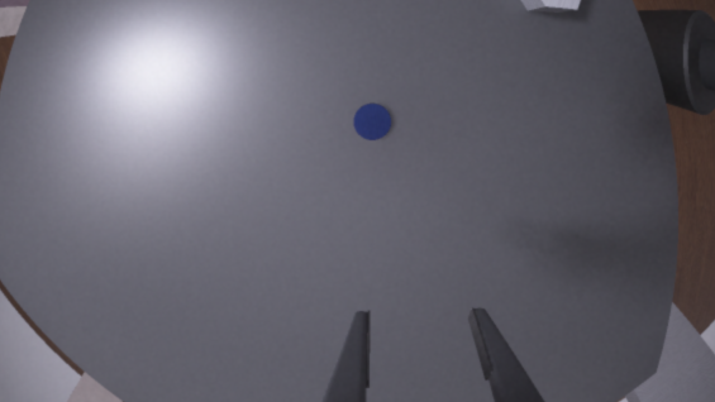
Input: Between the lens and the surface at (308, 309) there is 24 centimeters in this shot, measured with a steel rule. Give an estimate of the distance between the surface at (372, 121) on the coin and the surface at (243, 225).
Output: I get 11.6 centimeters.
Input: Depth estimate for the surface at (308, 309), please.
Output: 24 centimeters from the camera.
